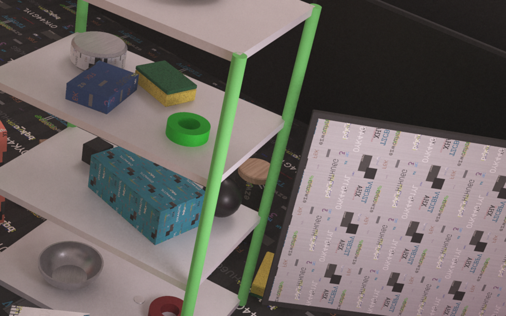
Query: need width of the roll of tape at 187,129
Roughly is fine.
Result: Looks like 0.06 metres.
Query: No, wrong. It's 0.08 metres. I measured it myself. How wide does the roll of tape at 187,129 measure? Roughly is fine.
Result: 0.08 metres, as you mentioned.
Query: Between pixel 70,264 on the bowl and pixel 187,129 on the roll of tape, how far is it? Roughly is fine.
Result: I get 0.59 metres.
